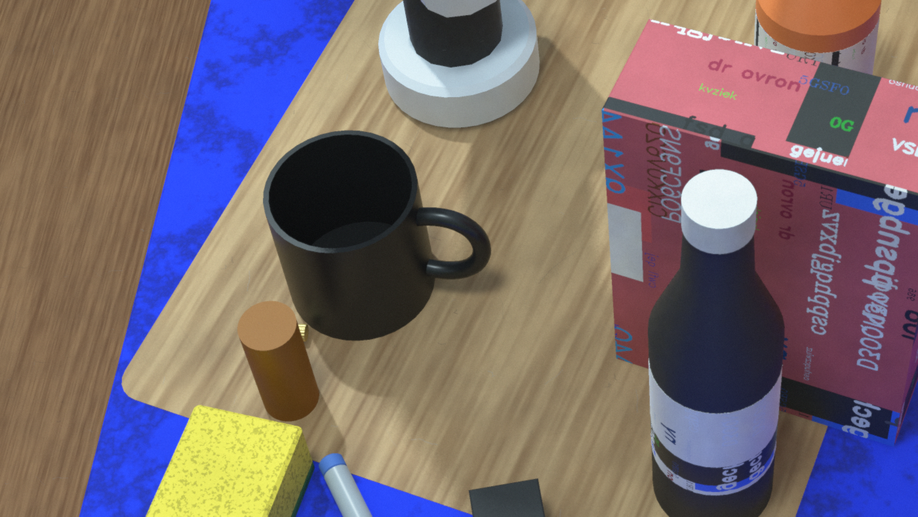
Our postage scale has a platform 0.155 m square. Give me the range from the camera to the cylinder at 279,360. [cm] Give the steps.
Physical size: about 2.9 cm
Opposite edges: (251, 370), (306, 352)
Size in pixels = sqrt((306 - 251)^2 + (370 - 352)^2) = 58 px
Focal length: about 1770 px
Distance = focal length * physical size / size in pixels = 1770 * 2.9 / 58 = 88.5 cm
